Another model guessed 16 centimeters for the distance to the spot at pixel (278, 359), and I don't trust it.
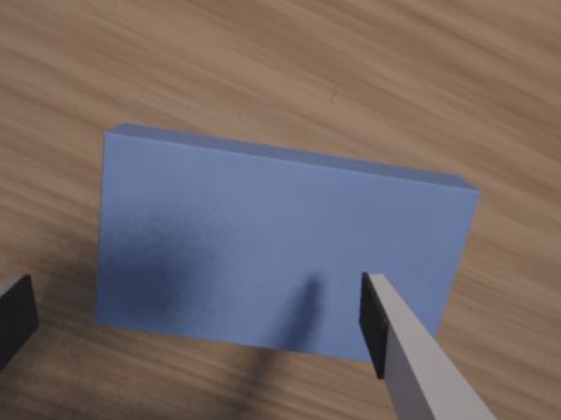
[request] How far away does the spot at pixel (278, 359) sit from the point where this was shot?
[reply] 20.5 centimeters
